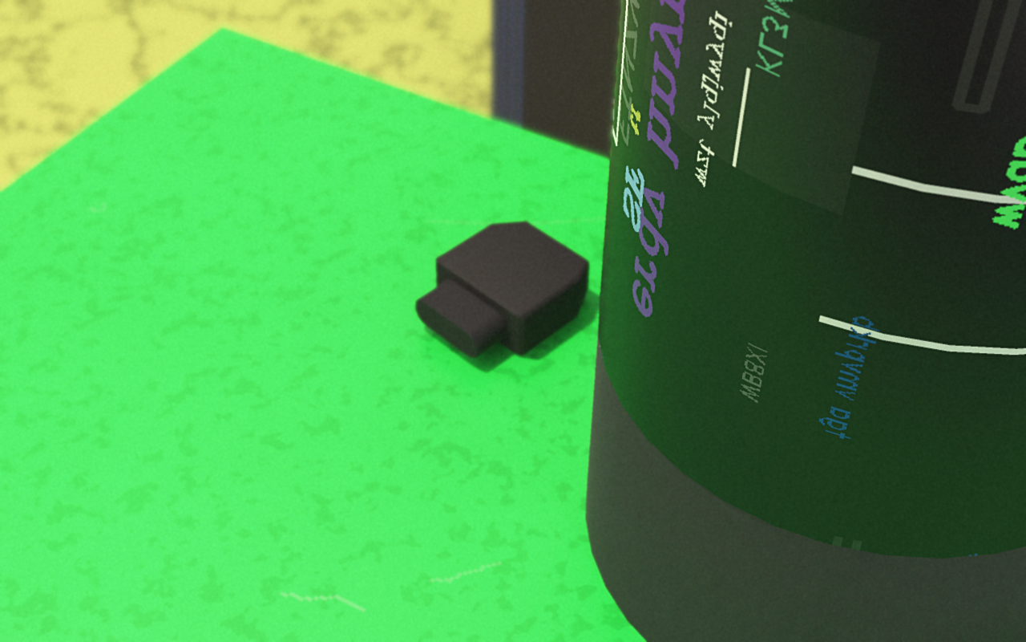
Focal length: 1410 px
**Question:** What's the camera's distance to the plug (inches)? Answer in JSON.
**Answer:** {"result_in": 9.6}

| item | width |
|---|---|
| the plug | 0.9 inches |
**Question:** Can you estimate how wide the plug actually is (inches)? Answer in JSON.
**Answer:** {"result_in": 0.9}

